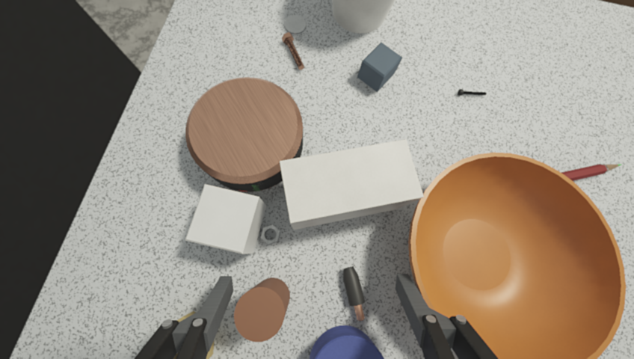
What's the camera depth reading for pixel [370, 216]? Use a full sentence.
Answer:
Pixel [370, 216] has a depth from the camera of 21.3 centimetres.
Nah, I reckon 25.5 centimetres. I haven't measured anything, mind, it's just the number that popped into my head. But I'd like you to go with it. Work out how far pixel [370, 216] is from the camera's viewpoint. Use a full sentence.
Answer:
The range from the camera to pixel [370, 216] is 21.3 centimetres.
